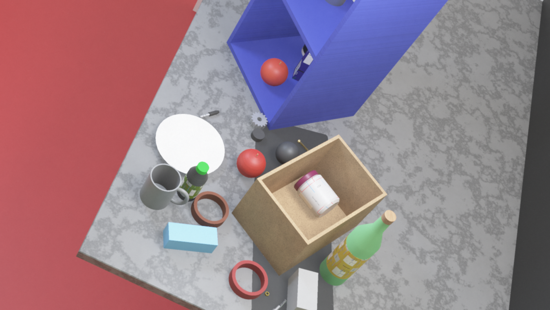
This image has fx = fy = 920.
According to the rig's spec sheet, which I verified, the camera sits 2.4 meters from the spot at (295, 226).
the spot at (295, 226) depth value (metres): 2.4
